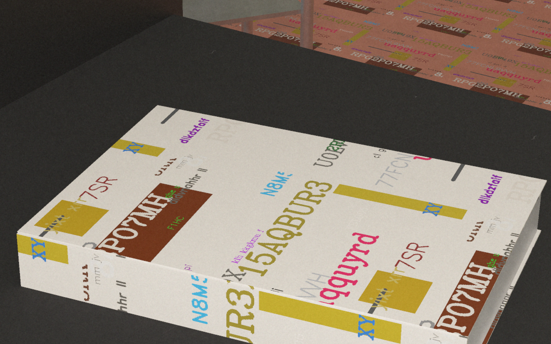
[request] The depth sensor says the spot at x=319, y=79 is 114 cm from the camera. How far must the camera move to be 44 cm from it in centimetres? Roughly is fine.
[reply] 70
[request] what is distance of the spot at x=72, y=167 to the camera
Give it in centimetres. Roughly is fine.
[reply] 101
